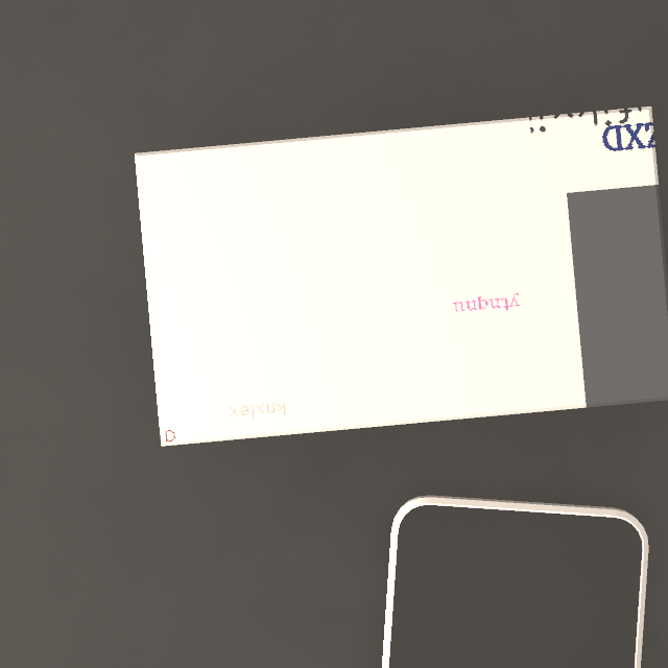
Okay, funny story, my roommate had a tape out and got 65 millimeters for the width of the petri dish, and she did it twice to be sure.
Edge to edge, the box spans 67 millimeters.
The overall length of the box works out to 119 millimeters.
